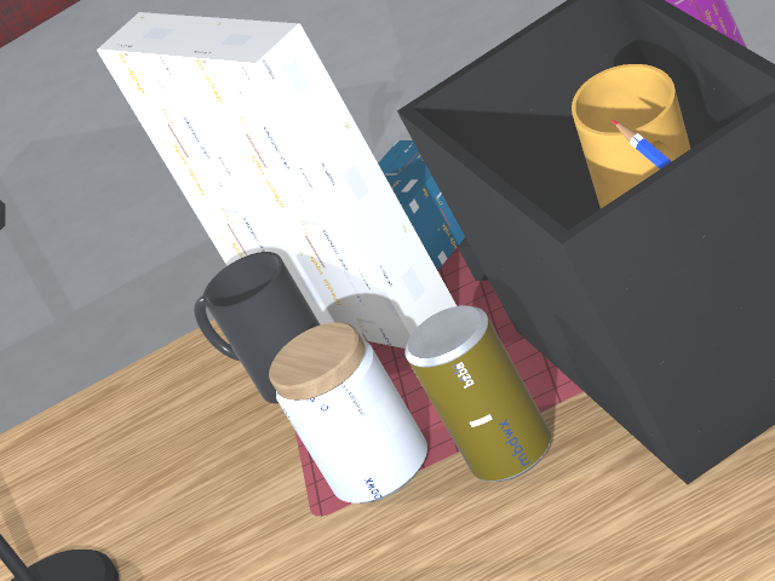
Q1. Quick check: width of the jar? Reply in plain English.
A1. Close to 0.08 m.

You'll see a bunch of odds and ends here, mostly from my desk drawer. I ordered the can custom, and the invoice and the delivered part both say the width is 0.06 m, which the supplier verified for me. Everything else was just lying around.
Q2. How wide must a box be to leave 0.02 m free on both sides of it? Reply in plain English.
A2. Going by the figure you gave, it's 0.1 m.

